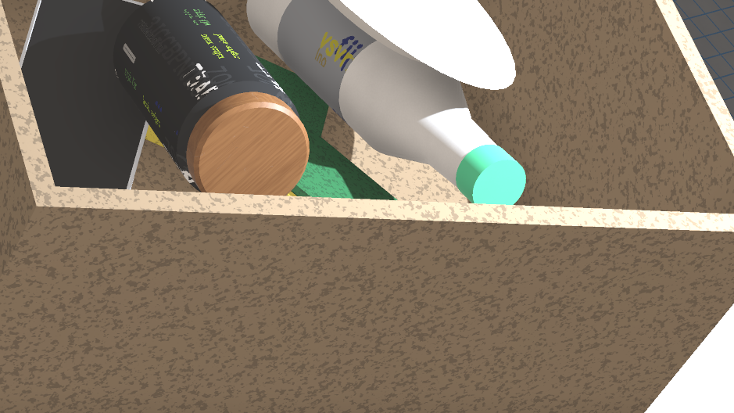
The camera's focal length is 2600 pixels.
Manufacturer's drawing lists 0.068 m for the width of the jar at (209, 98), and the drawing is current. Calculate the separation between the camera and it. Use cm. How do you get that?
Actual size ≈ 6.8 cm (as stated)
Opposite edges: (160, 140), (261, 64)
Size in the image = sqrt((261 - 160)^2 + (140 - 64)^2) = 126 px
Depth = focal length * actual size / size in the image = 2600 * 6.8 / 126 = 140.3 cm
